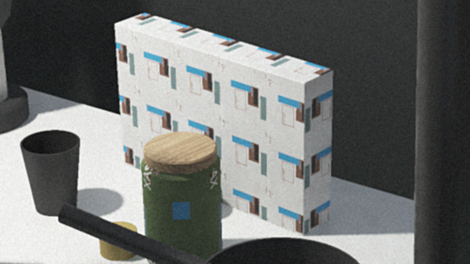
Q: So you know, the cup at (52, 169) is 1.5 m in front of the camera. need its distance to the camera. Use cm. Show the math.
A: Distance from the camera = 150.0 cm (as stated)
Answer: 150.0 cm
